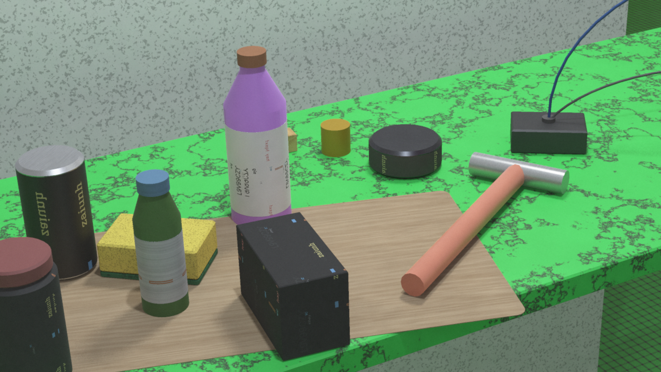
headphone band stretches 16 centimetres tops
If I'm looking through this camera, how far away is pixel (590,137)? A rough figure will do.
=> 147 centimetres.
